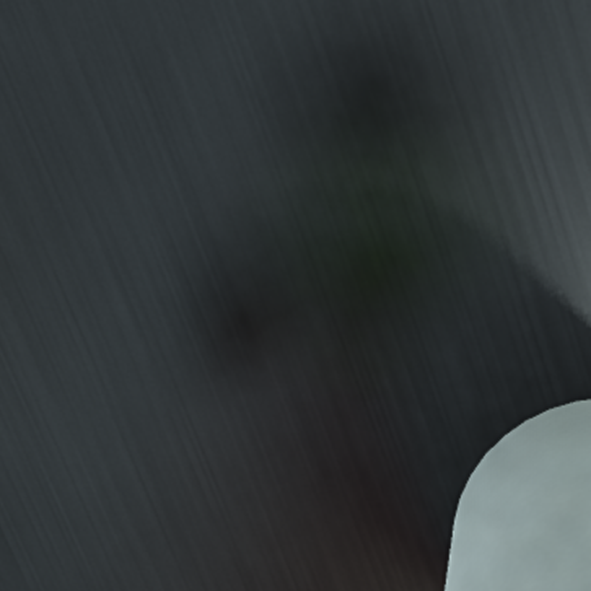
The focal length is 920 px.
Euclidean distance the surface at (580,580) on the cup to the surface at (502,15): 9.7 cm
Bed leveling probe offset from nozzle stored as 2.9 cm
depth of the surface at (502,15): 15.5 cm
